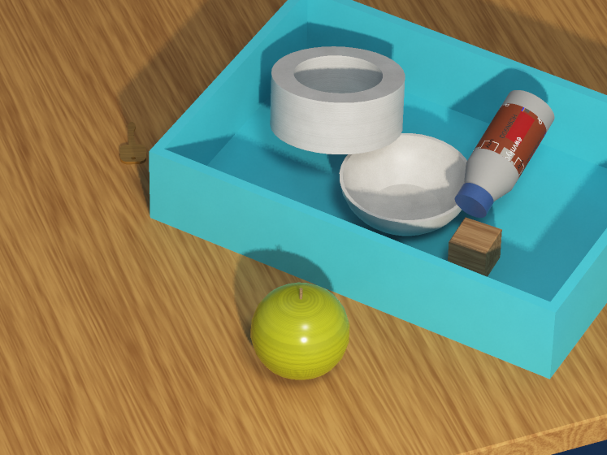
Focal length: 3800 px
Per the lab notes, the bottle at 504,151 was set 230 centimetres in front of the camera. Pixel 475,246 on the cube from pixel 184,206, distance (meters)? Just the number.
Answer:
0.18
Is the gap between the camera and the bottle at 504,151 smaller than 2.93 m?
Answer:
Yes.
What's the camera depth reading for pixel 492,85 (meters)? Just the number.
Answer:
2.39
